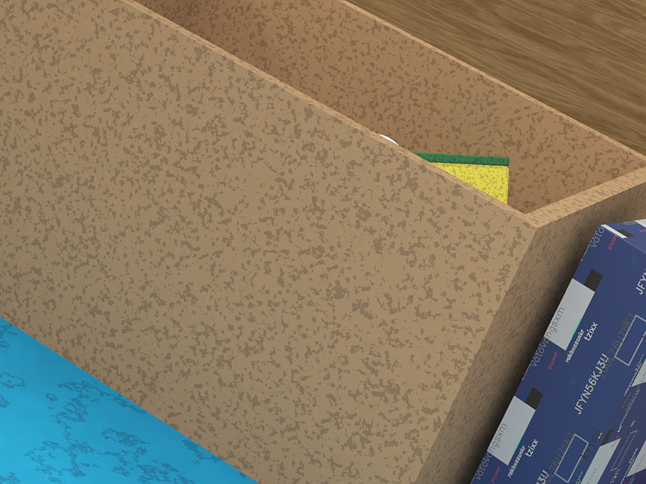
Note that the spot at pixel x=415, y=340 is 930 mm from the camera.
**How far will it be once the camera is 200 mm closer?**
730 mm.

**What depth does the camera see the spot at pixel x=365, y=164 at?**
928 mm.

